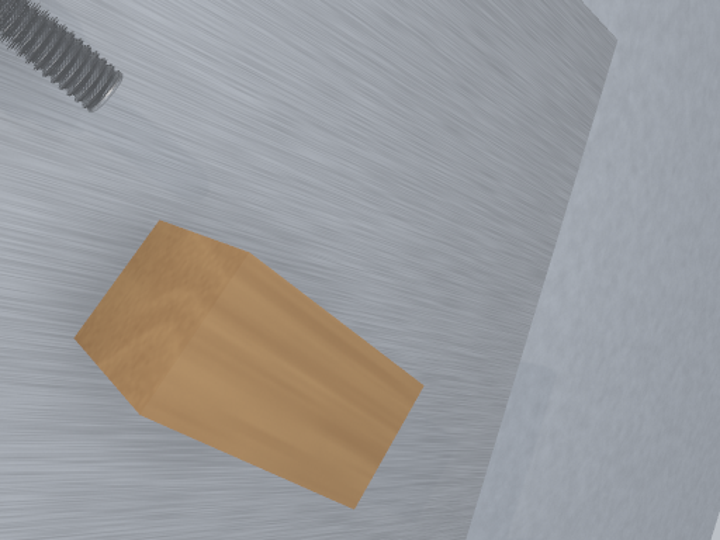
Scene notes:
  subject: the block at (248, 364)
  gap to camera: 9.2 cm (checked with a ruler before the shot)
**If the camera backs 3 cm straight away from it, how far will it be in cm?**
That would be 12.2 cm.

